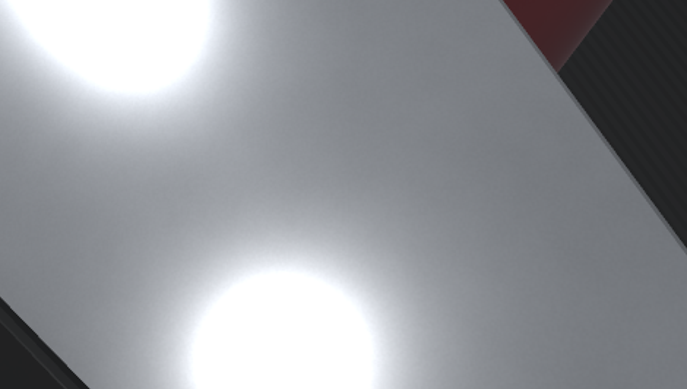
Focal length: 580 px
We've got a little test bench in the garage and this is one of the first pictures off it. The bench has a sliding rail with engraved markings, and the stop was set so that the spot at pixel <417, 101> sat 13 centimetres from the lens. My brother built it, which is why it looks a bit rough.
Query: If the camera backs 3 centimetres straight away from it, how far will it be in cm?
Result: 16 centimetres
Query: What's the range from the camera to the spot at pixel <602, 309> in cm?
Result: 11.9 centimetres
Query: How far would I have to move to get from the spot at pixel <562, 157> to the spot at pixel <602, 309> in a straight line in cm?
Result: 3.1 centimetres
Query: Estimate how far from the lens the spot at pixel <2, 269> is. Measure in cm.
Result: 12 centimetres
